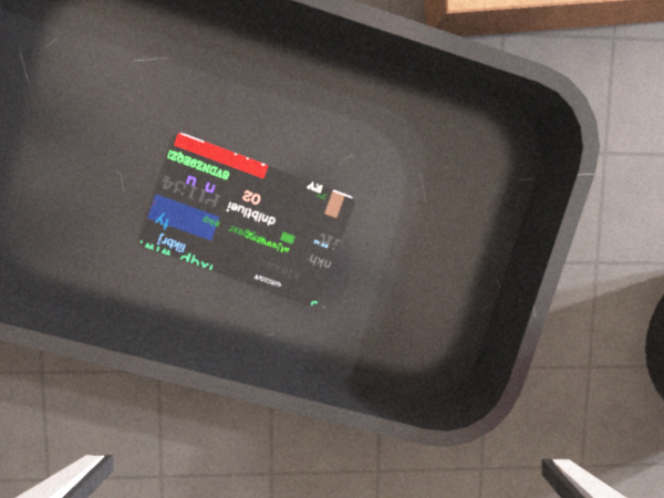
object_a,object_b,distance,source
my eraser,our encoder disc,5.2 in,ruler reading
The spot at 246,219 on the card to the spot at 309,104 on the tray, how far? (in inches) 2.3
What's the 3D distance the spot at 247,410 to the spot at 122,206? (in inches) 4.4
